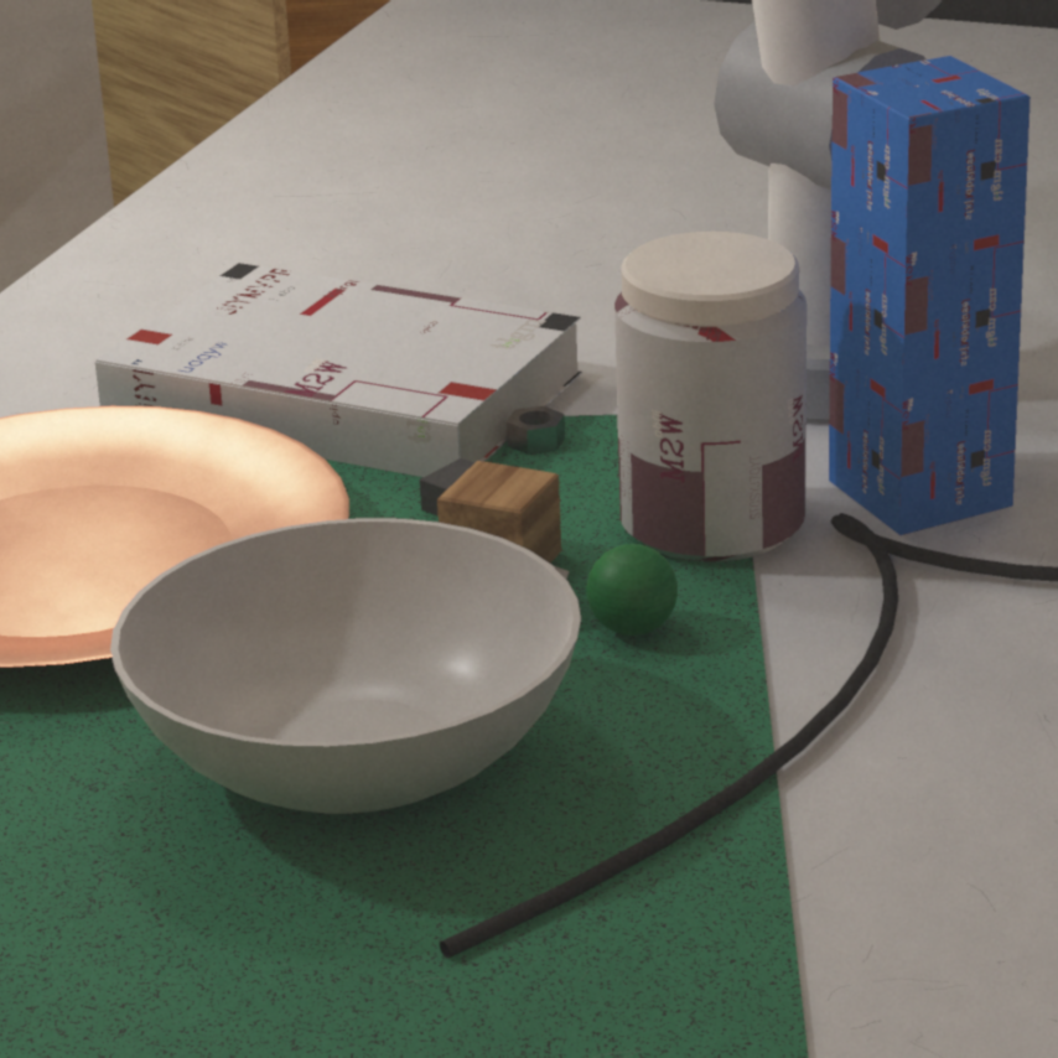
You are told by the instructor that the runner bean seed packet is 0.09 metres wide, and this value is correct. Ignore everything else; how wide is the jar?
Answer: around 0.09 metres
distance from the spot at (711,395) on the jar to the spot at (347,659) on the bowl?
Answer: around 0.2 metres
